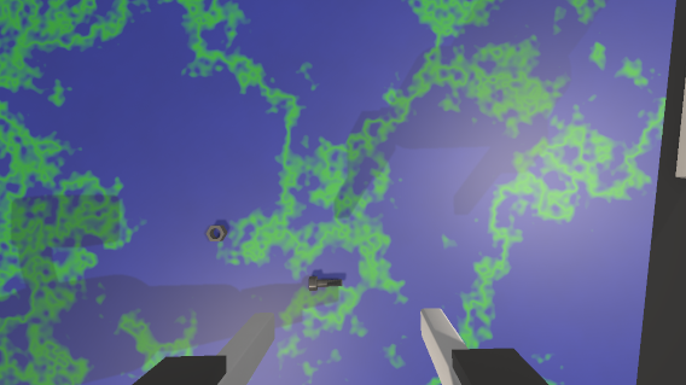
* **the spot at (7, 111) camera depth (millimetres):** 274
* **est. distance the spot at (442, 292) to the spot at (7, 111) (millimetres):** 394
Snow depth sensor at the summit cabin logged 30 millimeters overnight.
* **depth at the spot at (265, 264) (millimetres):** 258
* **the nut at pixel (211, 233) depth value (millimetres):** 258
